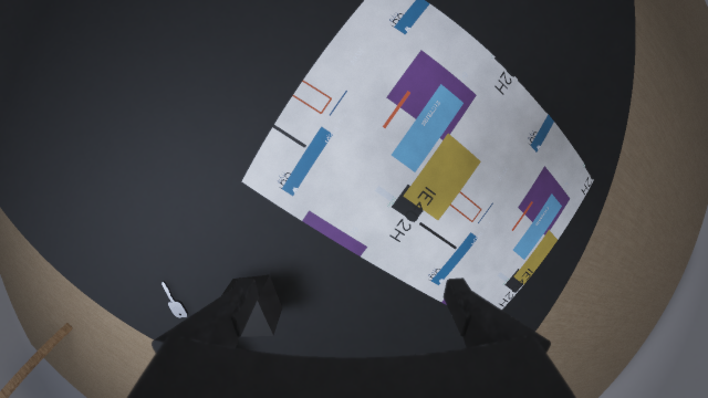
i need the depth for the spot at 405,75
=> 185 millimetres.
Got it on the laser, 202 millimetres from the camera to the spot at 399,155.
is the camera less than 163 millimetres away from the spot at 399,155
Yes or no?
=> No.
